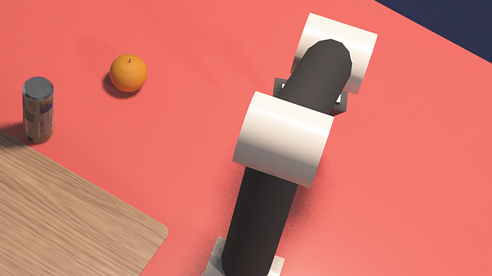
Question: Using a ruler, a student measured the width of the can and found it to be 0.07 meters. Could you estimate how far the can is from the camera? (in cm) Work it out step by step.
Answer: True size = 7.0 cm (given)
Endpoints: (22, 109), (53, 109)
Apparent size = 53 - 22 = 31 px
Focal length ≈ 1190 px
Distance from the camera = focal length · true size / apparent size = 1190 · 7.0 / 31 = 268.7 cm
